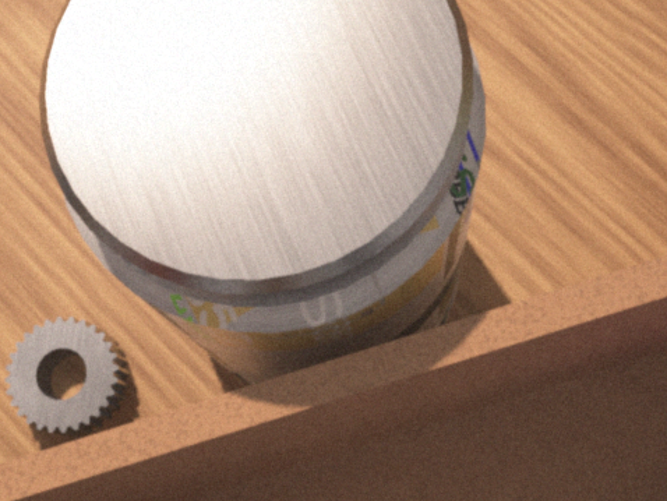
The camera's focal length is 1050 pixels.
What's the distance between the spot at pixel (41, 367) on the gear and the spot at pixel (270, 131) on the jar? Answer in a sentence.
The vector from the spot at pixel (41, 367) on the gear to the spot at pixel (270, 131) on the jar has a length of 158 mm.
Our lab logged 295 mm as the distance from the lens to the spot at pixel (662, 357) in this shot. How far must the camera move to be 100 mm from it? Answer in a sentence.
It works out to 195 mm.
